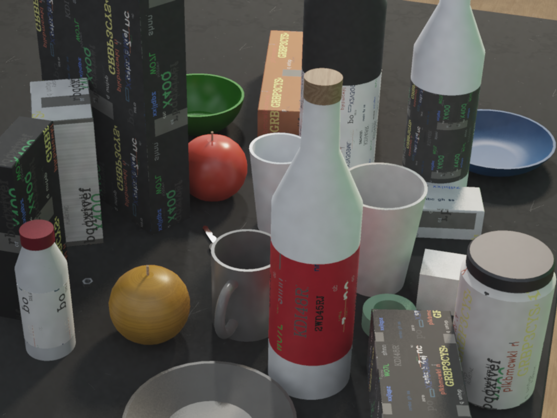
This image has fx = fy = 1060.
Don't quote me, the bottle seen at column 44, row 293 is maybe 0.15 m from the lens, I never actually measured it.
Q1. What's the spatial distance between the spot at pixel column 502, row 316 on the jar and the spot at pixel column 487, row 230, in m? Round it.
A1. 0.31 m

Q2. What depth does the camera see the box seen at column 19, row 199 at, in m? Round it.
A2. 0.96 m

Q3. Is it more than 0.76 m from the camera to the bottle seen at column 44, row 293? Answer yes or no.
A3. yes

